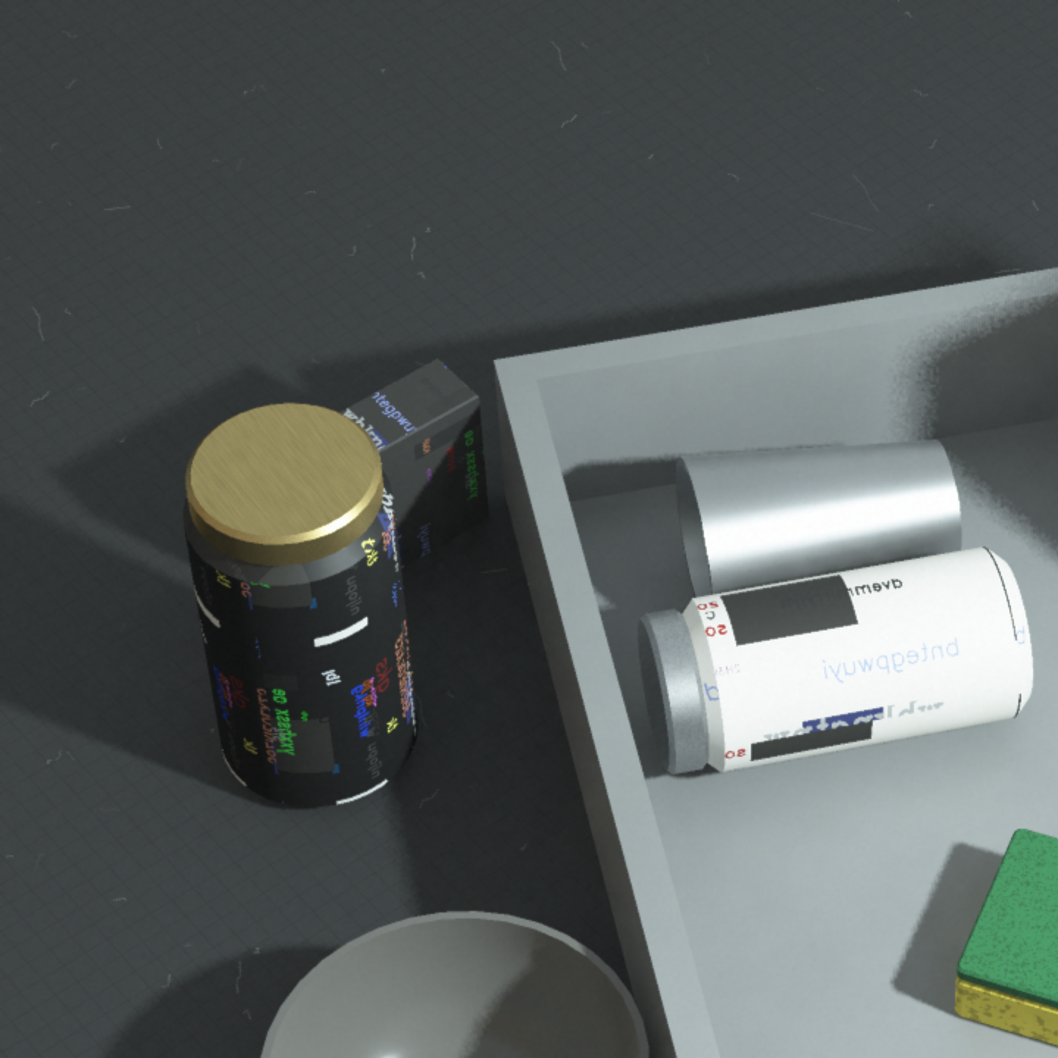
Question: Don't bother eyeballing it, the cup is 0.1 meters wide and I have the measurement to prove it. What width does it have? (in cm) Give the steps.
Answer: Real size ≈ 10.0 cm (your figure)
So the width is 10.0 cm.
